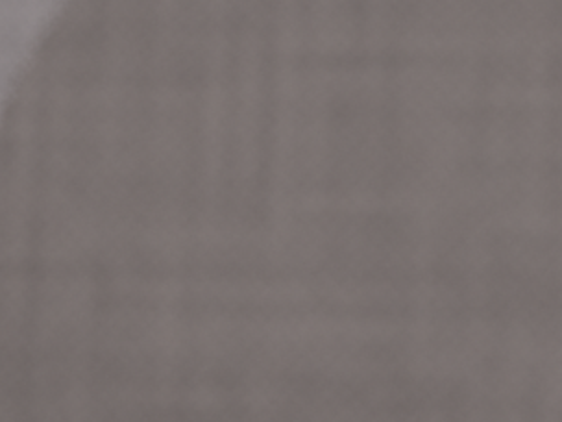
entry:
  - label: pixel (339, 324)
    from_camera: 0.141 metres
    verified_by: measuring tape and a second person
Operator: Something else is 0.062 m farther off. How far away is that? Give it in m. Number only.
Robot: 0.203
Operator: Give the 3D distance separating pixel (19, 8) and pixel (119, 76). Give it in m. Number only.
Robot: 0.017
